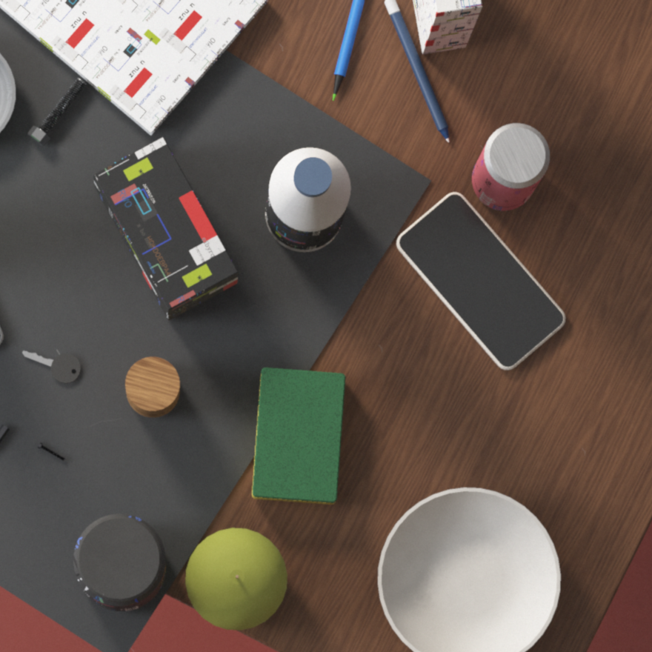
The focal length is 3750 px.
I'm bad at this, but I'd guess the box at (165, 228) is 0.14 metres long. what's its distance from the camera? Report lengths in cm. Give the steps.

True size ≈ 13.6 cm
Edge pixels: (126, 156), (205, 300)
Size in pixels = √((205 - 126)² + (300 - 156)²) = 164 px
Depth = focal length × true size / size in pixels = 3750 × 13.6 / 164 = 311.0 cm
